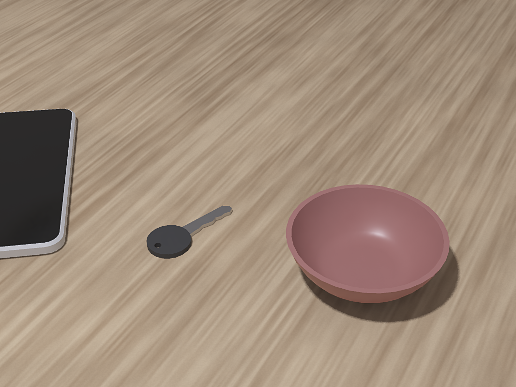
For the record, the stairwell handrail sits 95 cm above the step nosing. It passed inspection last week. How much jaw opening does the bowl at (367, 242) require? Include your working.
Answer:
Depth: about 39.8 cm
Endpoints: (287, 243), (449, 243)
Size in the image = 449 - 287 = 162 px
Focal length: about 750 px
Actual size = depth * size in the image / focal length = 39.8 * 162 / 750 = 8.6 cm
